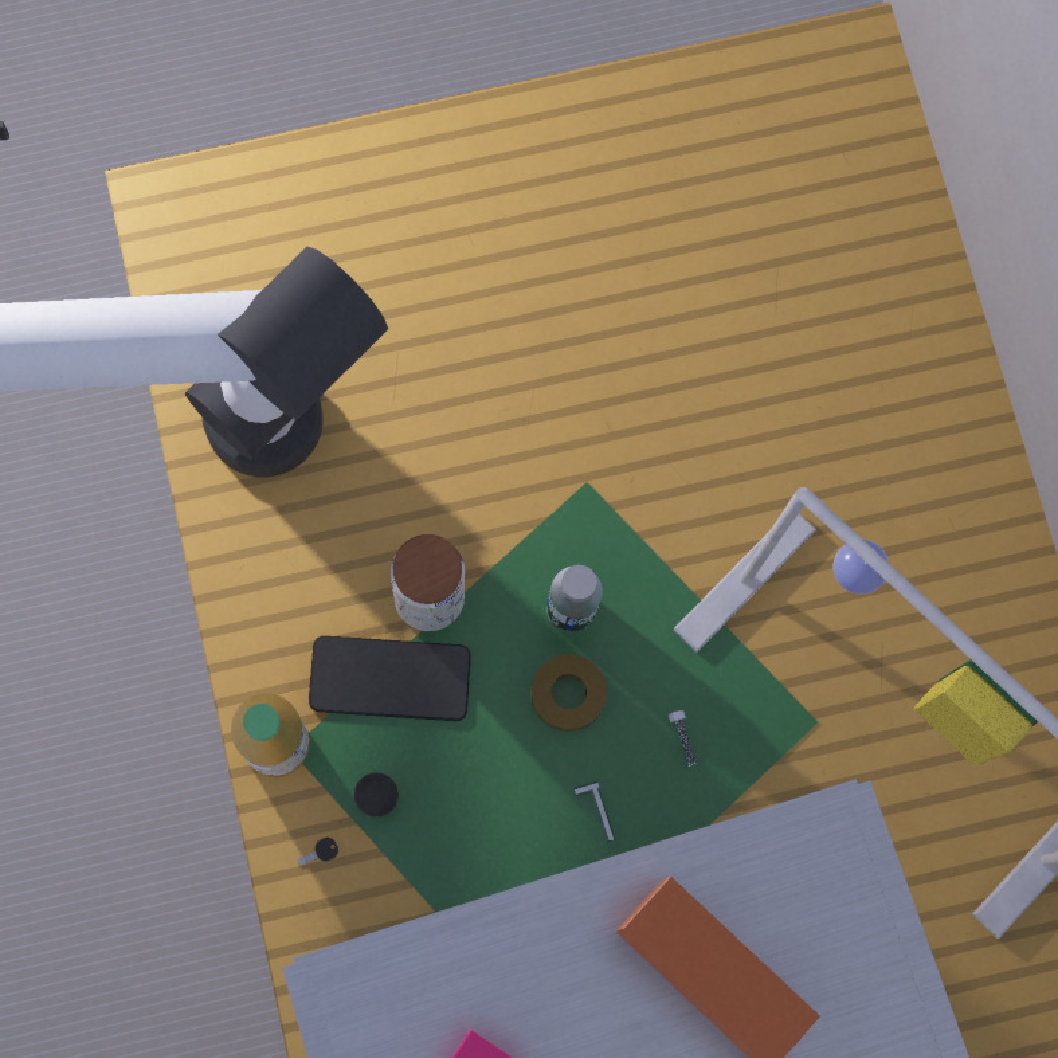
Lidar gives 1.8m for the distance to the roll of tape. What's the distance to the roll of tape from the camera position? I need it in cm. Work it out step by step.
Distance ~ 180.0 cm (given)
Answer: 180.0 cm
